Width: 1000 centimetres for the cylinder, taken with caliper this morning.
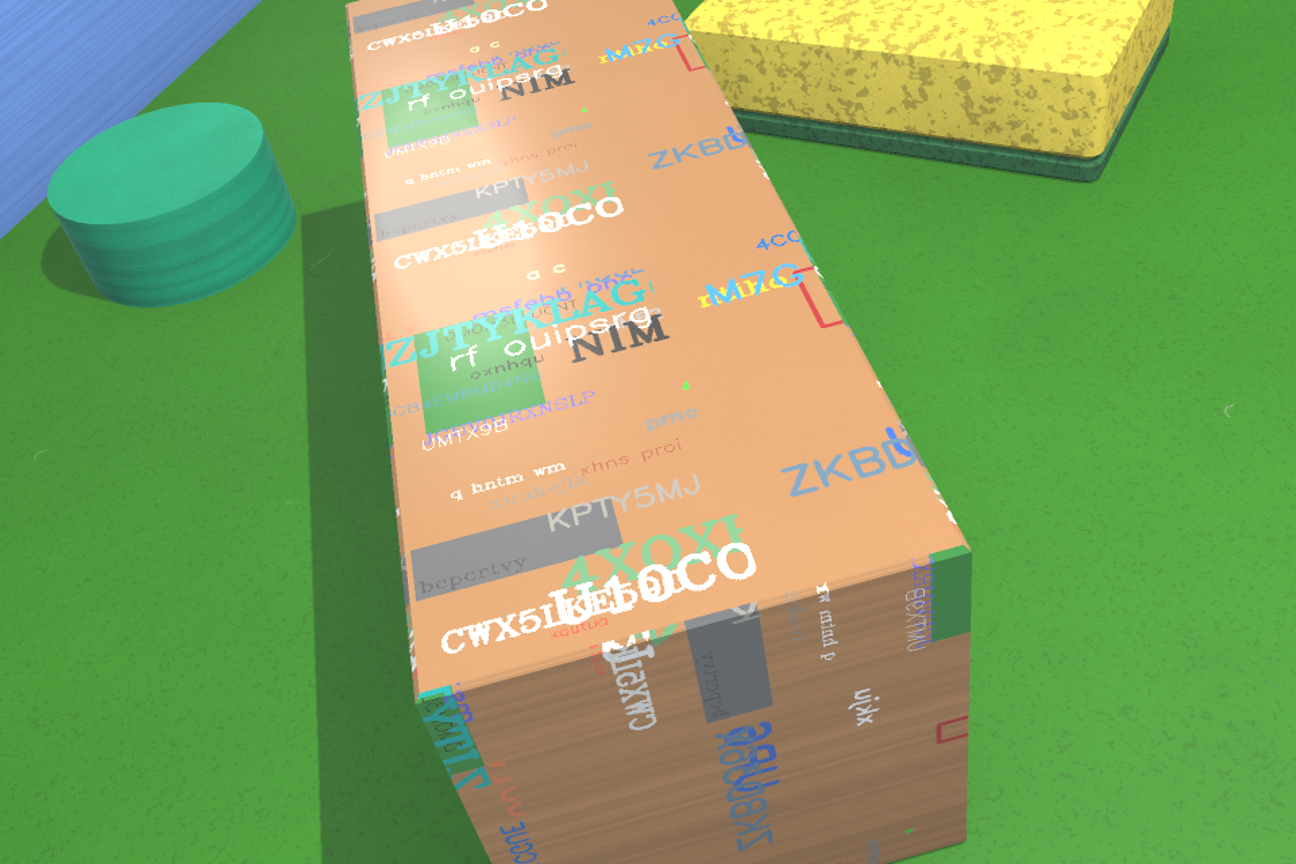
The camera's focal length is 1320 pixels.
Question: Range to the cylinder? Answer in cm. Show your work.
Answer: 1000 centimetres can't be right, so I'll go by the picture.
Physical size: about 5.6 cm
Edge pixels: (73, 247), (276, 163)
Size in the image = sqrt((276 - 73)^2 + (247 - 163)^2) = 220 px
Depth = focal length * physical size / size in the image = 1320 * 5.6 / 220 = 33.6 cm
